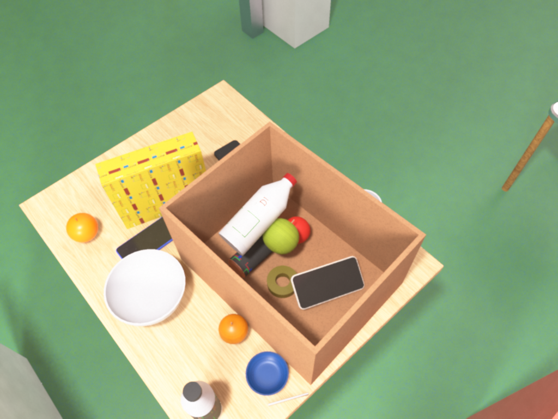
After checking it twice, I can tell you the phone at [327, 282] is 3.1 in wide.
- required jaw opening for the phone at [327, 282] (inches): 3.1
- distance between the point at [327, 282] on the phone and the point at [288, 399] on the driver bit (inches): 10.2
